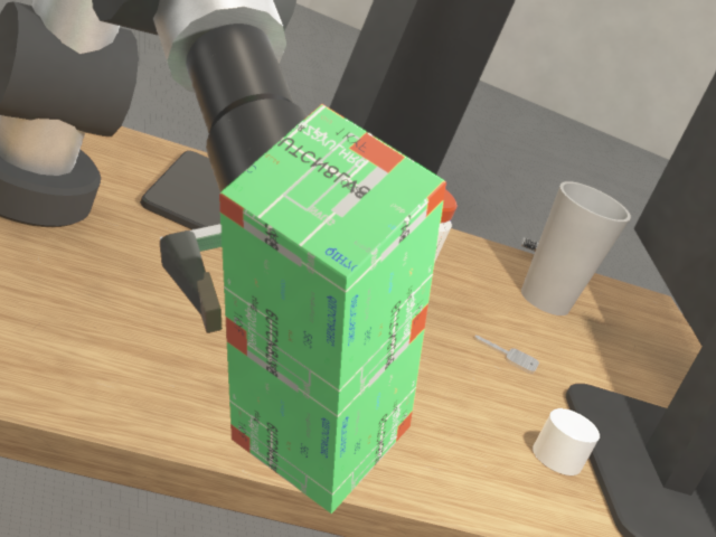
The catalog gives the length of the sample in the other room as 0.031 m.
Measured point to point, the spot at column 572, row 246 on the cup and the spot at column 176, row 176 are 0.363 m apart.
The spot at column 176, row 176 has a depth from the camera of 1.288 m.
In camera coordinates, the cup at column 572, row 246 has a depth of 1.328 m.
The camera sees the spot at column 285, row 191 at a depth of 0.602 m.
